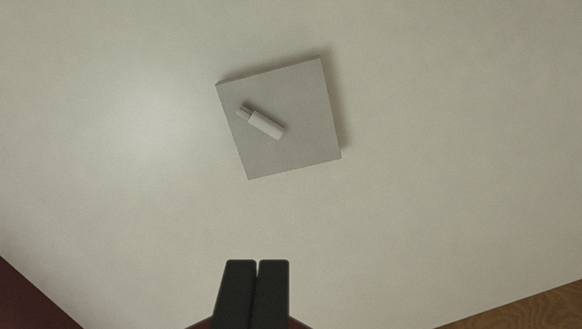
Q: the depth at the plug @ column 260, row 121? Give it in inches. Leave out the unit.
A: 13.8
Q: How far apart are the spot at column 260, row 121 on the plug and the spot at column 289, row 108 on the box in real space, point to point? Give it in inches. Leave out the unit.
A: 1.4
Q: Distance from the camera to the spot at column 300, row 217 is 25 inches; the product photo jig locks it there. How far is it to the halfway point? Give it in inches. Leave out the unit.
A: 12.5
